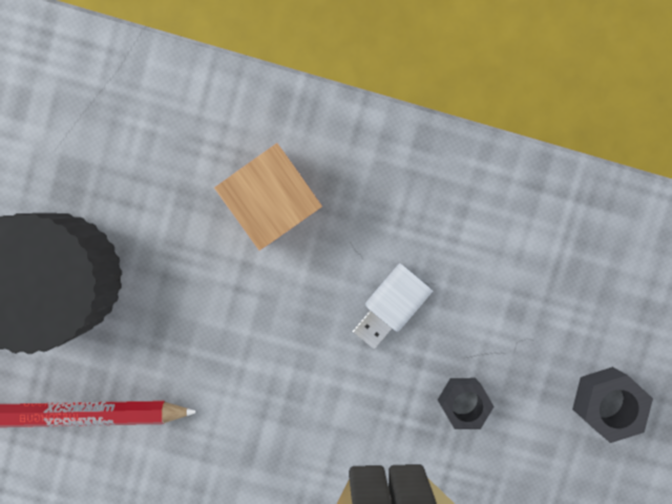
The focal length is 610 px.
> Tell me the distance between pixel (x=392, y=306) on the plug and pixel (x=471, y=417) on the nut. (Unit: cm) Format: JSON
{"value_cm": 5.9}
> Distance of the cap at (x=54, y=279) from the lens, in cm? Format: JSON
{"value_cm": 22.7}
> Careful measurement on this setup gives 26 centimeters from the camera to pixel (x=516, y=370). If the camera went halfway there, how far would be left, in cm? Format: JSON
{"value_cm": 13}
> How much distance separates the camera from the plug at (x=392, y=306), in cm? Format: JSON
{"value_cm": 24.9}
